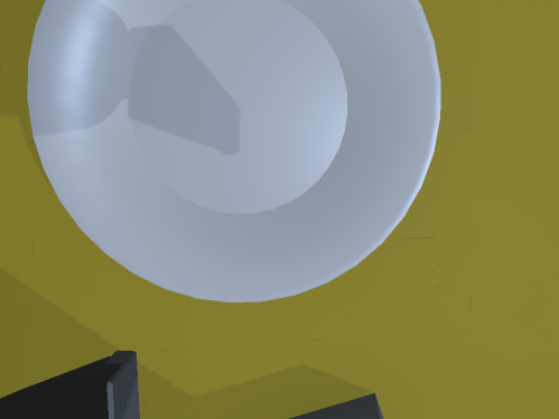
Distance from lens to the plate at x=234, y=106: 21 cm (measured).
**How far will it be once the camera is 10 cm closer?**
11 cm

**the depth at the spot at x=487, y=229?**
about 21.7 cm

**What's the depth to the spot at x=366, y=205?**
about 20.6 cm

